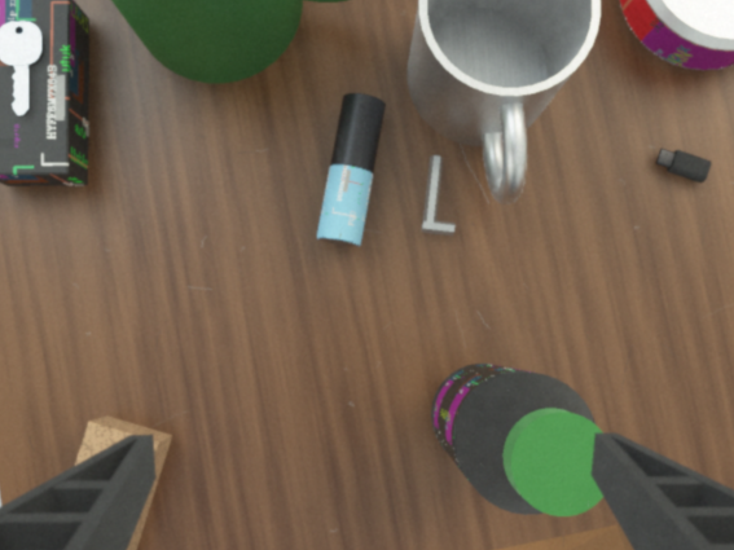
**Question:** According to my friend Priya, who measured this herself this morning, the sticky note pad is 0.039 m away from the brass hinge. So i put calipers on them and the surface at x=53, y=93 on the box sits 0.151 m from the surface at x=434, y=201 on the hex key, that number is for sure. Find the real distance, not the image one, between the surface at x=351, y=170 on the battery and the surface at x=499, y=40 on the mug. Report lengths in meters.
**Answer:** 0.084 m.

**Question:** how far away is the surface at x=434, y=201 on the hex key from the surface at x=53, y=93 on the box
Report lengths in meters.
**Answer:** 0.151 m.

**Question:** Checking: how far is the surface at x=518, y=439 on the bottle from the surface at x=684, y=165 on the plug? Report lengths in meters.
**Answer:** 0.176 m.

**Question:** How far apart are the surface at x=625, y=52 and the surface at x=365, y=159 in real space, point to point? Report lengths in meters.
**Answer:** 0.12 m.

